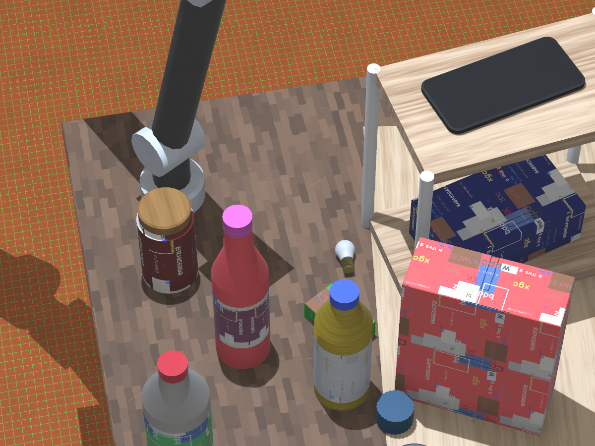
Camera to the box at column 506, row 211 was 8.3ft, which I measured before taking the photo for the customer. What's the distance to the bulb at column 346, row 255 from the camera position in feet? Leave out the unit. 8.5
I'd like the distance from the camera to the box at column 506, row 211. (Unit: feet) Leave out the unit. 8.3
